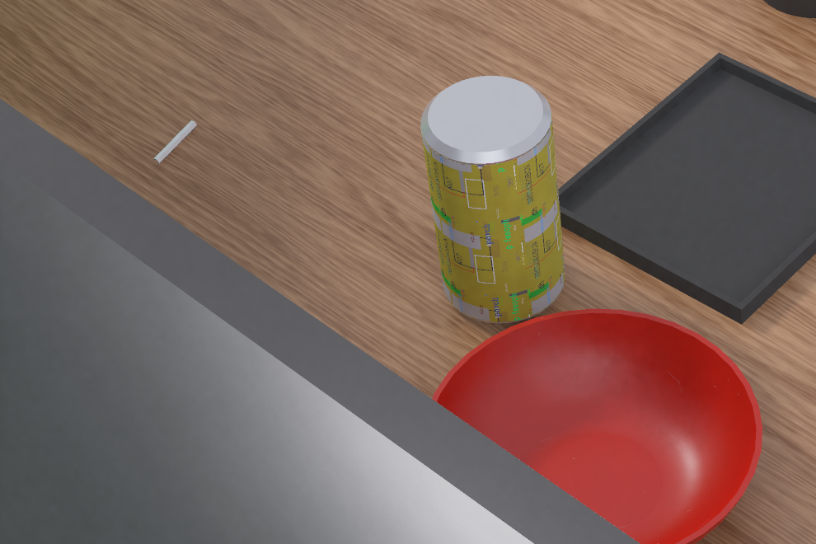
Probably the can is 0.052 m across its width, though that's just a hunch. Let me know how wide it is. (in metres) 0.065
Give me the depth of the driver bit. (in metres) 1.262
